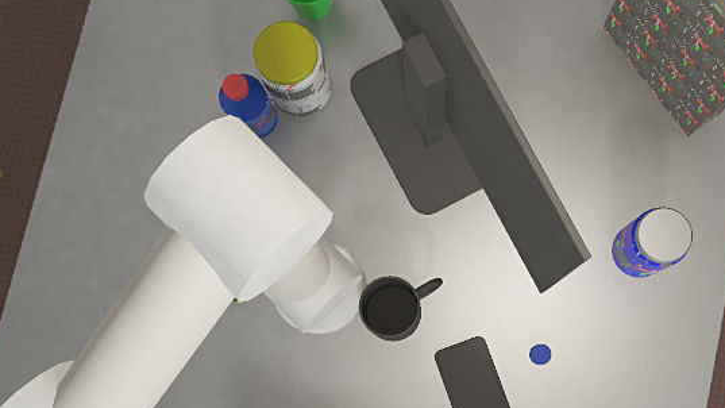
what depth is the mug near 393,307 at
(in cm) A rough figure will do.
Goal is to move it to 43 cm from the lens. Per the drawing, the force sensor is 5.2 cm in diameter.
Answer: 127
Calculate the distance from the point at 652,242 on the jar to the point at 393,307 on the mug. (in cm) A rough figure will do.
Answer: 35
